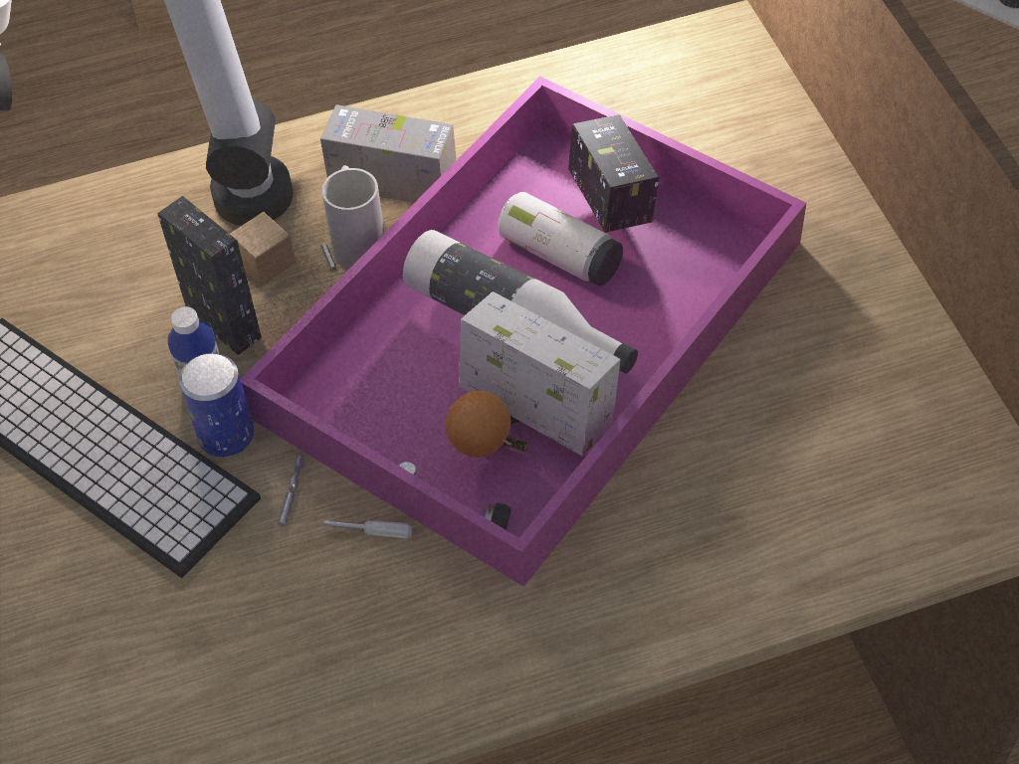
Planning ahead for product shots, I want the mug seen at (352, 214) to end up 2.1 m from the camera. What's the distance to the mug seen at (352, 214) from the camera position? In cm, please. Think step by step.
Real span ≈ 6.5 cm
Opposite edges: (327, 220), (380, 212)
Span in pixels = sqrt((380 - 327)^2 + (220 - 212)^2) = 54 px
Focal length ≈ 1710 px
Distance = focal length * real span / span in pixels = 1710 * 6.5 / 54 = 205.8 cm
